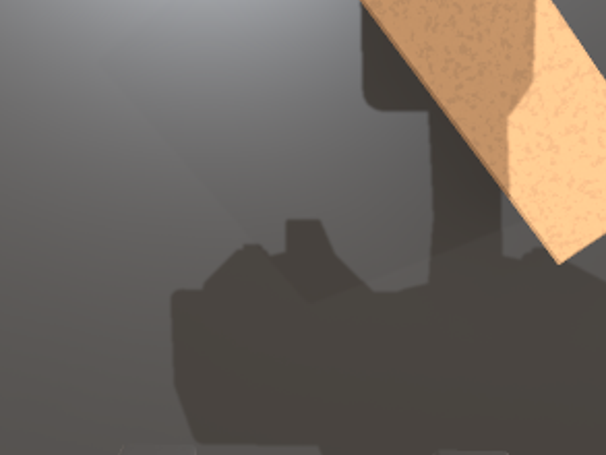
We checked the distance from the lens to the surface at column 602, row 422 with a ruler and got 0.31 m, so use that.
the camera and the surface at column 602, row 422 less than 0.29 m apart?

No.

